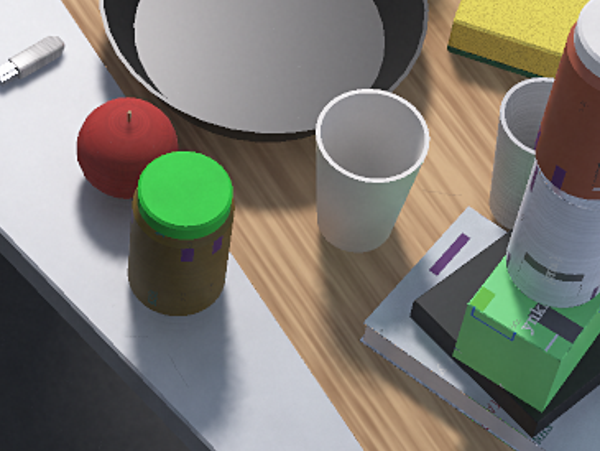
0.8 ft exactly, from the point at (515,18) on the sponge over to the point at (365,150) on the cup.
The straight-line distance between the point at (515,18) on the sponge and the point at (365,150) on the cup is 0.8 ft.
